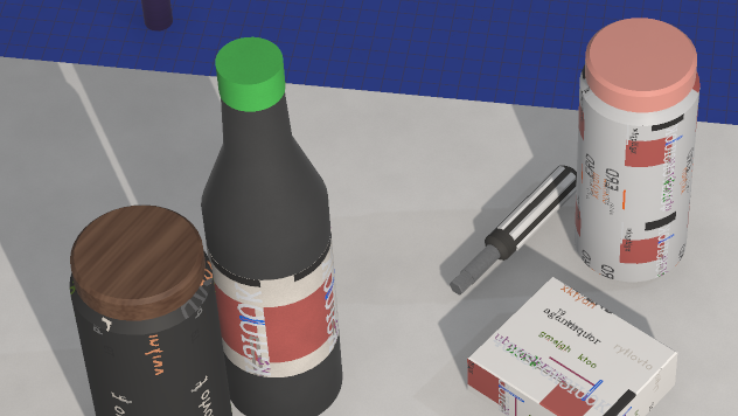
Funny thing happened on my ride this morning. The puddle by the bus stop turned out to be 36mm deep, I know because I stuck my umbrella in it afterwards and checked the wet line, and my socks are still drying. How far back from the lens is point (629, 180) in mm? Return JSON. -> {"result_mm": 1239}
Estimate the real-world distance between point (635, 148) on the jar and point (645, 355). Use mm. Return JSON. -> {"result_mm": 106}
